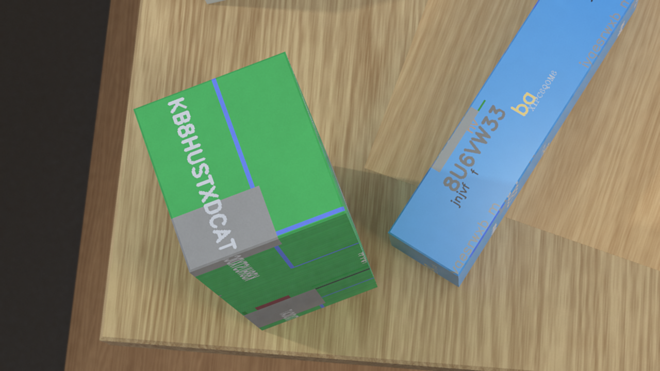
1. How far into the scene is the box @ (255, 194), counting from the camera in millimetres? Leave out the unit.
554
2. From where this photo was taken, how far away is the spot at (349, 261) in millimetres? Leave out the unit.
648
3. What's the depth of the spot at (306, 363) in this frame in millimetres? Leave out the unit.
1458
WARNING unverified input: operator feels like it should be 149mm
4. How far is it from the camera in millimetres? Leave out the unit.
1458
